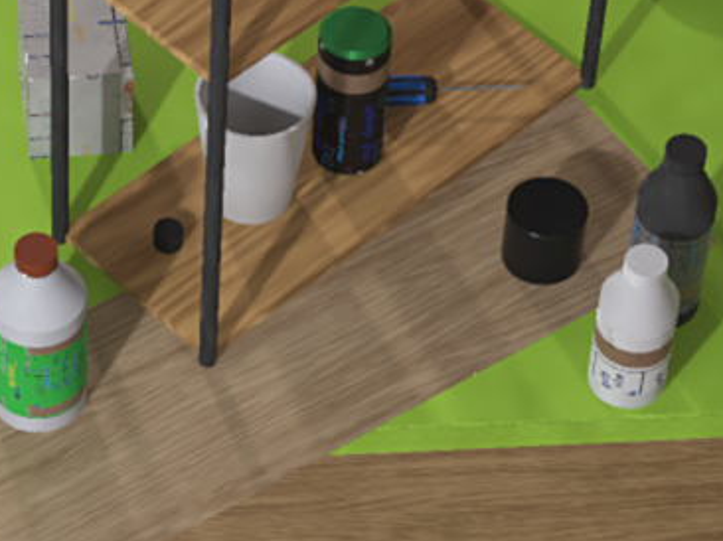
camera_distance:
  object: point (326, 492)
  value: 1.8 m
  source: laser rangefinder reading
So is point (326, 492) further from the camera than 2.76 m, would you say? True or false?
false
